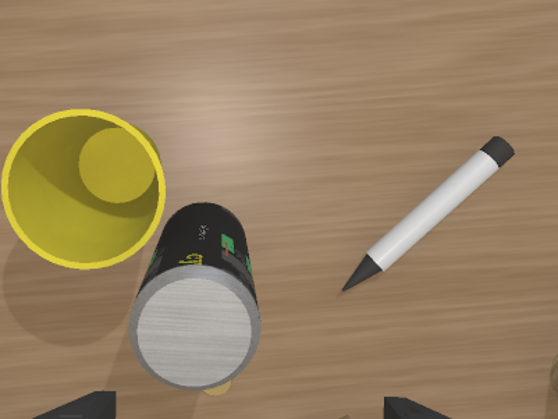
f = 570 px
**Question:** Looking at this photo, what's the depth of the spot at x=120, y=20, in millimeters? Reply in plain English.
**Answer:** Maybe 323 millimetres.

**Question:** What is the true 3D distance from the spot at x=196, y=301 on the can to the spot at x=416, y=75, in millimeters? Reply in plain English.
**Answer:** About 207 millimetres.

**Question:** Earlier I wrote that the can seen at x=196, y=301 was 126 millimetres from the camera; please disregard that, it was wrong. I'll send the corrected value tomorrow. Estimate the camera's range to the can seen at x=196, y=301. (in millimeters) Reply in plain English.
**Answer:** I'd say 223 millimetres.

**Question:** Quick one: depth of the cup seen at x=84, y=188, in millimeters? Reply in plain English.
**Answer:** Approximately 334 millimetres.

